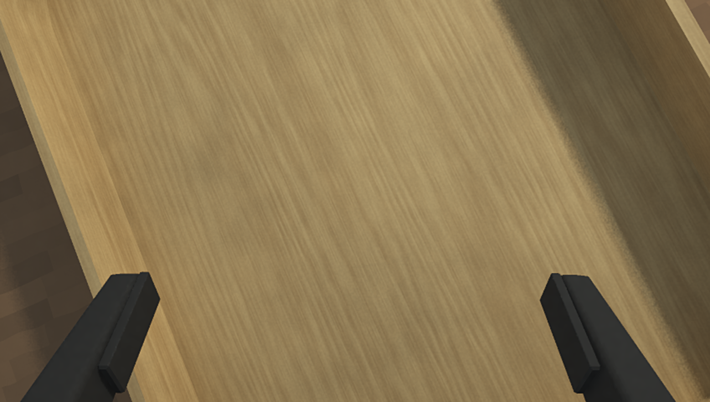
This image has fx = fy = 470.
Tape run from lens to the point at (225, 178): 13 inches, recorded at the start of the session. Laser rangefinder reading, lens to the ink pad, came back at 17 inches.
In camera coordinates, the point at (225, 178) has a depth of 13 inches.
